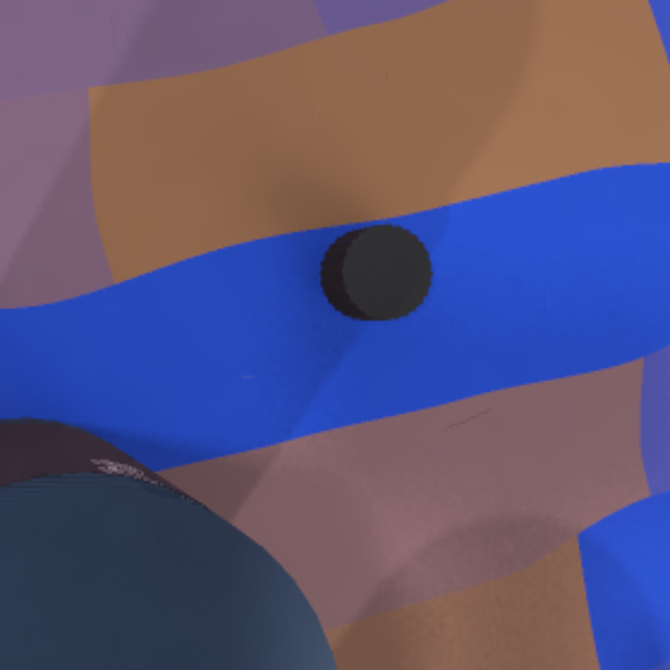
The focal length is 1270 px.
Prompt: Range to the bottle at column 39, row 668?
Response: The camera is separated from the bottle at column 39, row 668 by 12.8 centimetres.

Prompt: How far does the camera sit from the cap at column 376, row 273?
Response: Seen from the camera, the cap at column 376, row 273 lies at a depth of 27.5 centimetres.

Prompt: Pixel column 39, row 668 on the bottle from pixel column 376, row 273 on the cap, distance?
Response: Straight-line distance, pixel column 39, row 668 on the bottle to pixel column 376, row 273 on the cap: 15.9 centimetres.

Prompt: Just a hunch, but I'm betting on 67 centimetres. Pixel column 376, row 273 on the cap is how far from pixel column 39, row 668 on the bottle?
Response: A straight line from pixel column 39, row 668 on the bottle to pixel column 376, row 273 on the cap would be 15.9 centimetres long.

